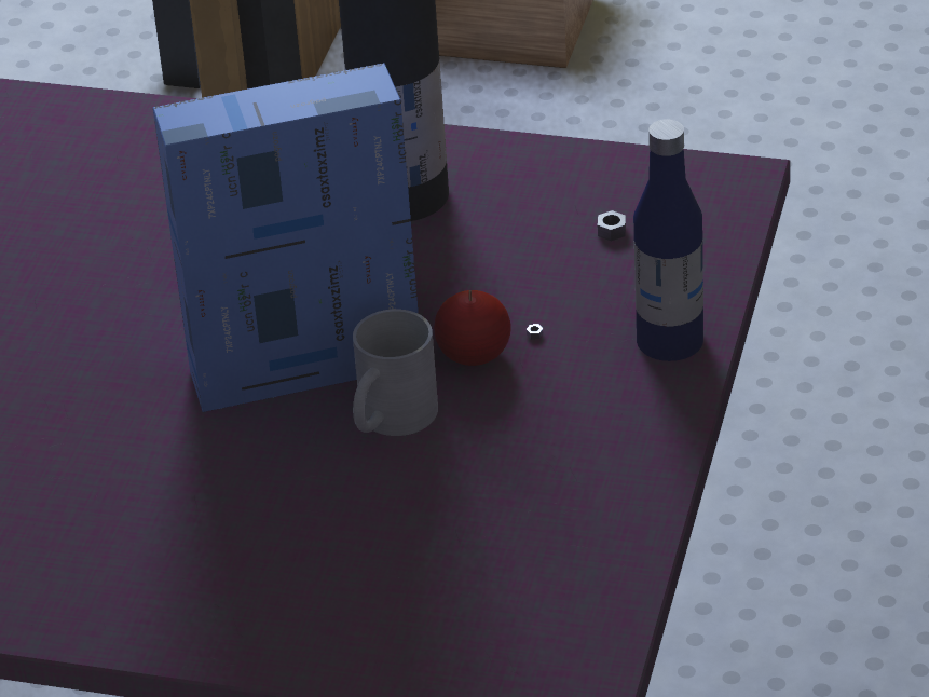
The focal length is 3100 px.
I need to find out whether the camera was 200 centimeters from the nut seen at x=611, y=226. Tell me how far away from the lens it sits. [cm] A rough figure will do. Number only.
289

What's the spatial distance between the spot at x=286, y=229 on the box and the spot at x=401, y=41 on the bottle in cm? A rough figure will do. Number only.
26

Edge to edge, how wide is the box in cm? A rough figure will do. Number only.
20

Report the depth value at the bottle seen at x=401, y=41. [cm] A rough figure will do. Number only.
280

